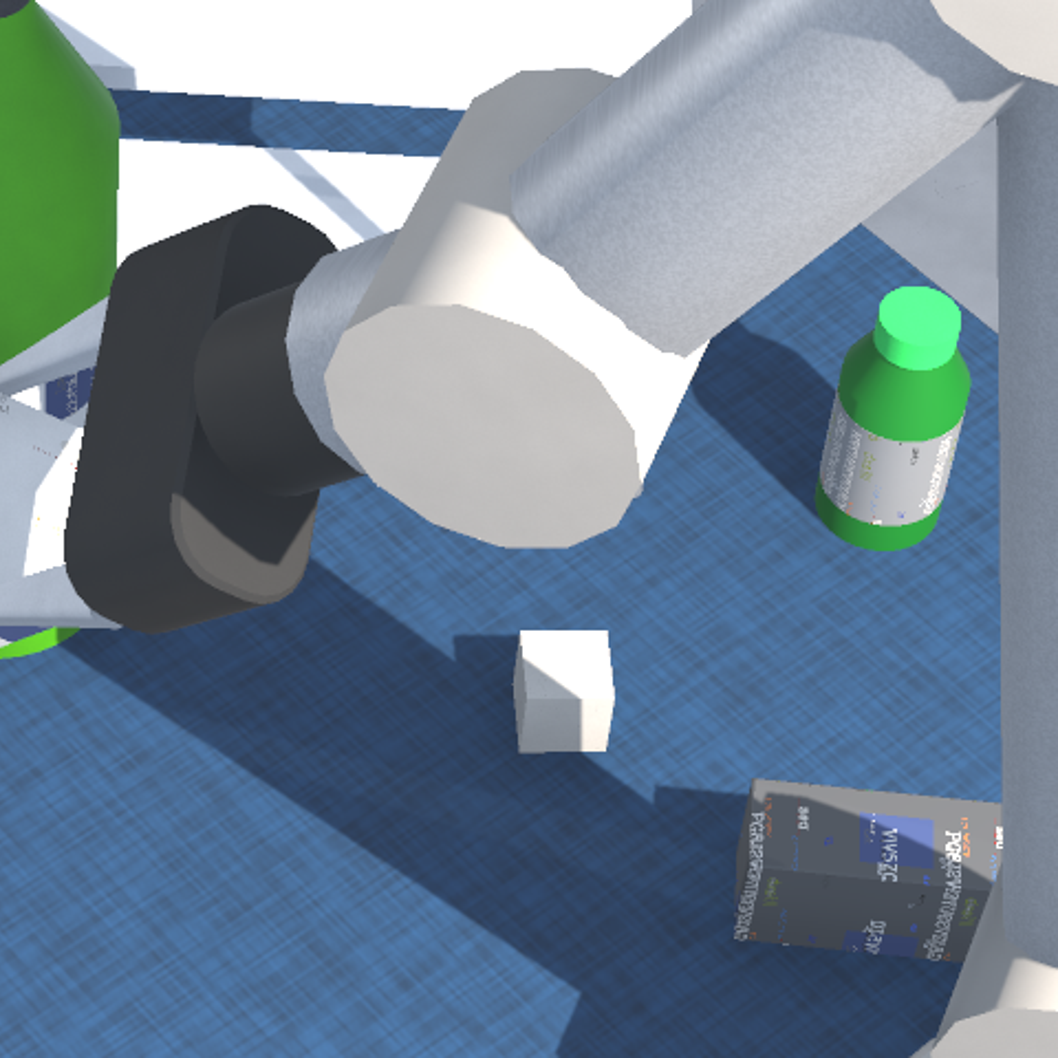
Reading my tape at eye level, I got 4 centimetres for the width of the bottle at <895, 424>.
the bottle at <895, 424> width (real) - 4 centimetres
